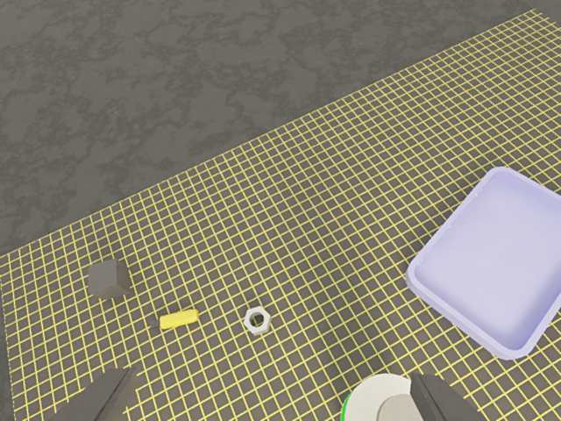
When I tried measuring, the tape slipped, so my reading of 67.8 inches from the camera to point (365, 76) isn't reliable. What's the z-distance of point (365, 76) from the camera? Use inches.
68.7

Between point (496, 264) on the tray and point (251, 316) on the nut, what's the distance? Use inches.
10.8

